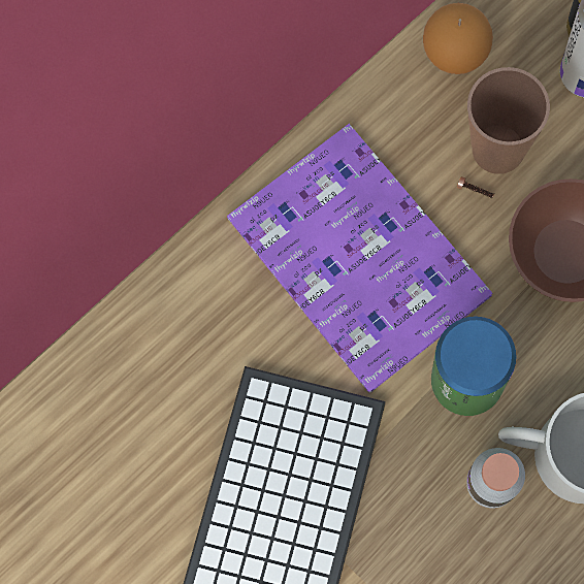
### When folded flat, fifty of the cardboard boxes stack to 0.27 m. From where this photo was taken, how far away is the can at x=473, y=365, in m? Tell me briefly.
1.073 m from the camera.

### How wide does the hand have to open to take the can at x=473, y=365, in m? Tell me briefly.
Something like 0.064 m.

